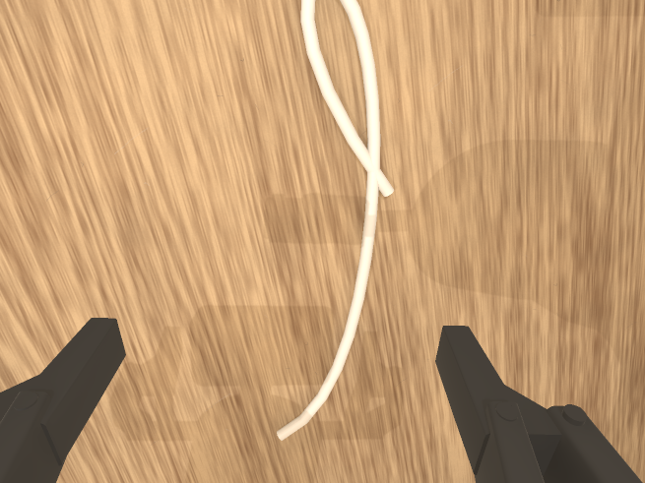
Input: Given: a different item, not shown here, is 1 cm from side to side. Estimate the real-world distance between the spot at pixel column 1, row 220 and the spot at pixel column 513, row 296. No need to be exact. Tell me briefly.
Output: Roughly 29 cm in a straight line.
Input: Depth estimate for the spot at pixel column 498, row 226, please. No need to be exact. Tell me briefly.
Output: 24 cm.
